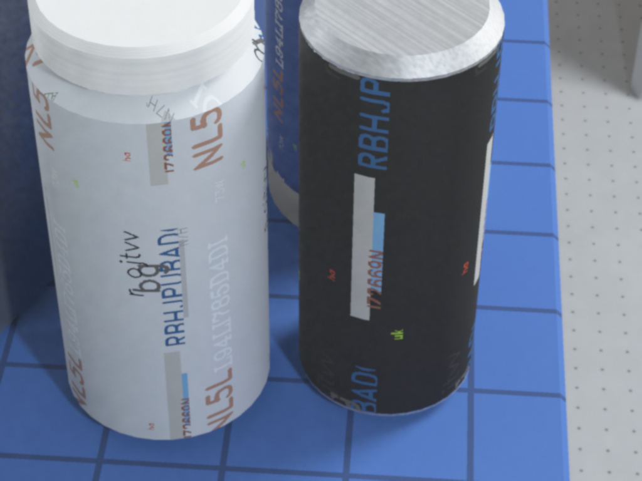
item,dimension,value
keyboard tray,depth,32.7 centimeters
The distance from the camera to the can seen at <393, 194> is 45.2 centimeters.
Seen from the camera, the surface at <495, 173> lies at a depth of 59.9 centimeters.
